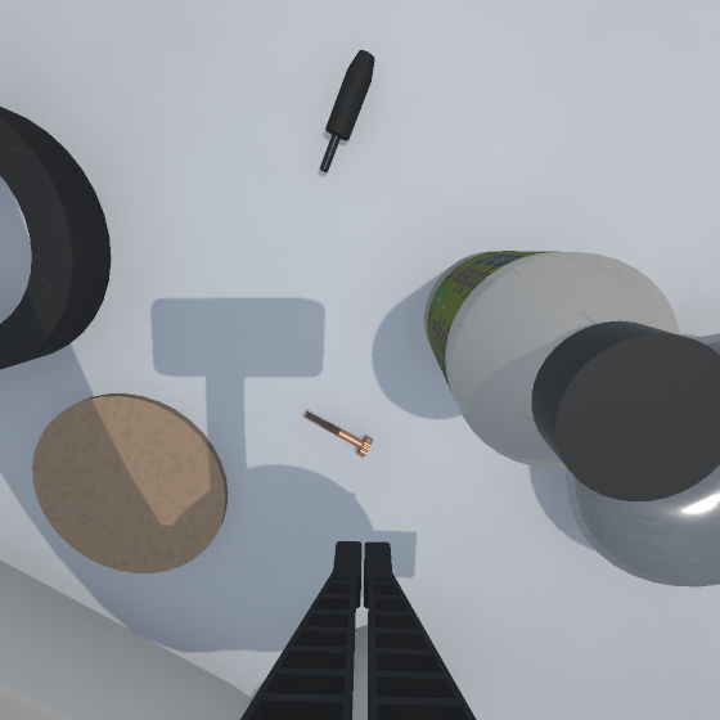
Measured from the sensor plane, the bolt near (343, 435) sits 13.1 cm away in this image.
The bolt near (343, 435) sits 13.1 cm from the camera.
